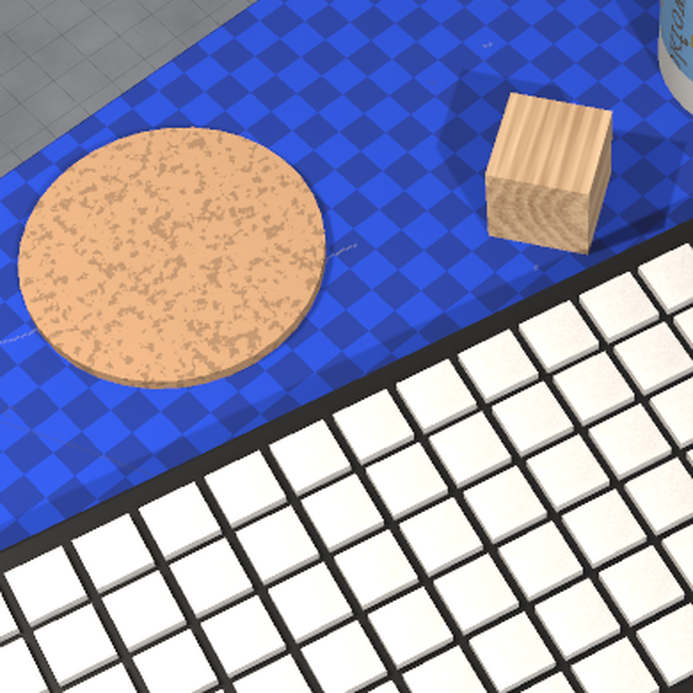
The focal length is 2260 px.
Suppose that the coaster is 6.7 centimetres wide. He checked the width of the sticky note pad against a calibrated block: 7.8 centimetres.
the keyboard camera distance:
45.5 centimetres
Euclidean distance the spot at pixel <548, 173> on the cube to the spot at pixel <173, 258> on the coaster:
8.6 centimetres
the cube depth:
48.5 centimetres
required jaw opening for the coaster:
6.7 centimetres
